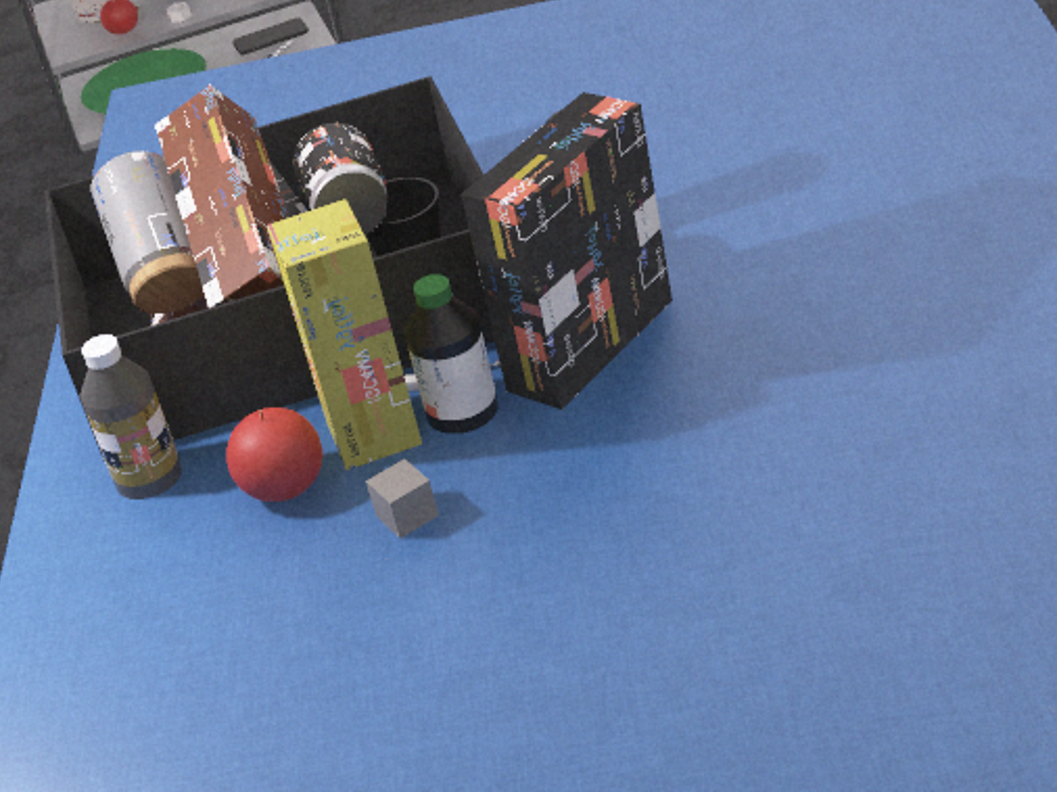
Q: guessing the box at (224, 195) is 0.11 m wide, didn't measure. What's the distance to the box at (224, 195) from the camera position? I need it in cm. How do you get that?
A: True span ≈ 9.2 cm
Edge pixels: (180, 204), (274, 176)
Span in pixels = √((274 - 180)² + (204 - 176)²) = 98 px
Focal length ≈ 1860 px
Distance = focal length · true span / span in pixels = 1860 · 9.2 / 98 = 174.6 cm
